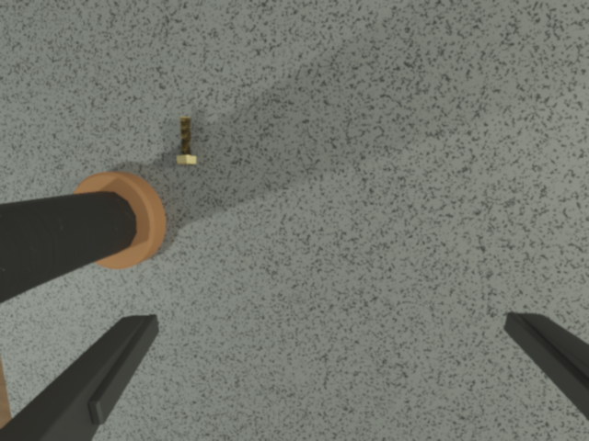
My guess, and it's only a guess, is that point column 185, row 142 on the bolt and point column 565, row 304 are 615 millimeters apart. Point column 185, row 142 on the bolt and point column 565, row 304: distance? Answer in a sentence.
Going straight from point column 185, row 142 on the bolt to point column 565, row 304 covers 326 millimeters.
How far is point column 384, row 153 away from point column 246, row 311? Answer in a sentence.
Between point column 384, row 153 and point column 246, row 311, the distance is 185 millimeters.
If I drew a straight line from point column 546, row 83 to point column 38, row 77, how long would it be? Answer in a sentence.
Taking depth into account, point column 546, row 83 and point column 38, row 77 are 428 millimeters apart.
